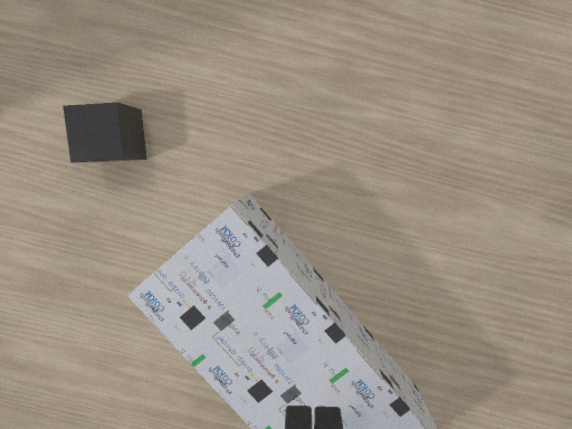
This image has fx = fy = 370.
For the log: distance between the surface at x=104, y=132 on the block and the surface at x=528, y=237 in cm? about 31 centimetres
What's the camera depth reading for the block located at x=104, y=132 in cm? about 24 centimetres
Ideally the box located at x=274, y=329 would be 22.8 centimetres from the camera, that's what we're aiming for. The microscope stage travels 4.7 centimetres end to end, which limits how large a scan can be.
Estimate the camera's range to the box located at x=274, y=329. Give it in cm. about 21.8 centimetres
